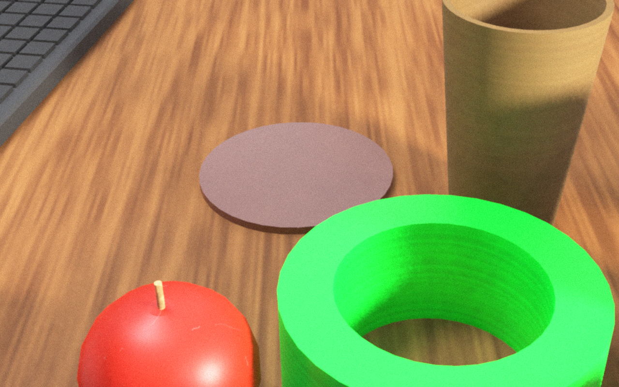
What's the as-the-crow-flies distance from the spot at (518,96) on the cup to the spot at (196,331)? 0.157 metres.
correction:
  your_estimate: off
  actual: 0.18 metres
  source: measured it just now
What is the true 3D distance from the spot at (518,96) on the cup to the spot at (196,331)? 0.18 metres.
